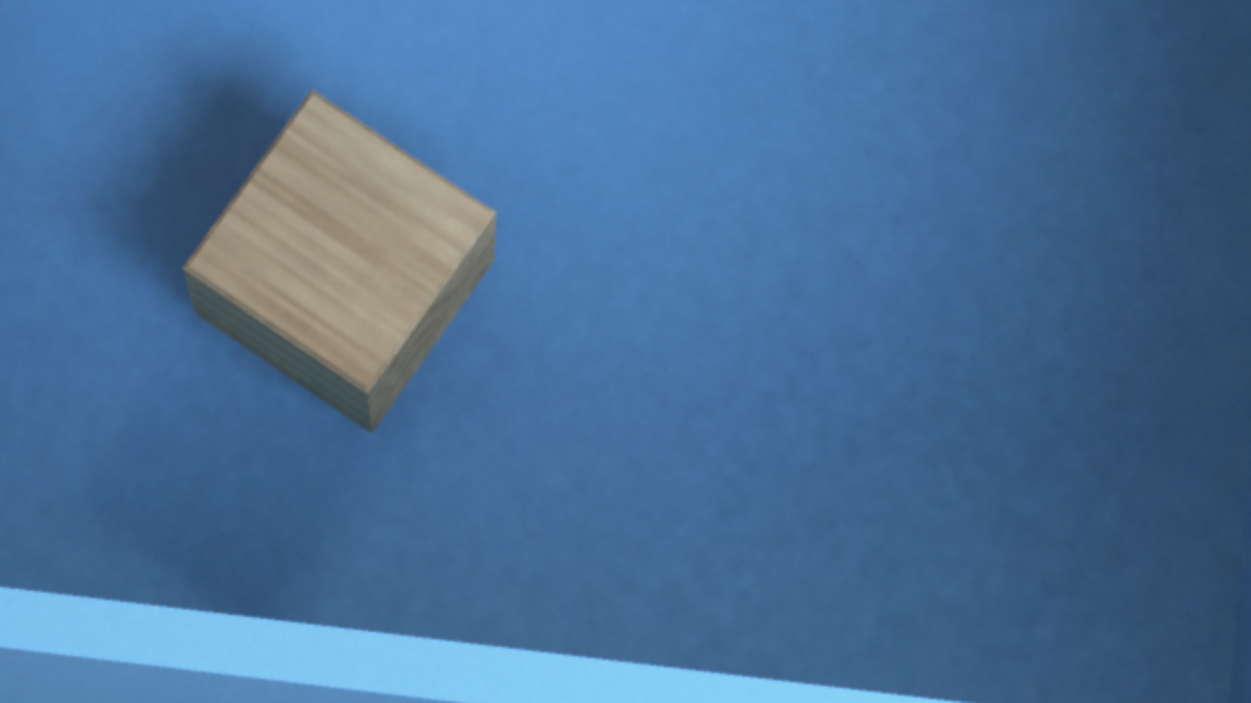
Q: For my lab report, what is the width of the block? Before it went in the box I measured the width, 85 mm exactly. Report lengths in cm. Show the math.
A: True size = 8.5 cm (from the question)
Answer: 8.5 cm
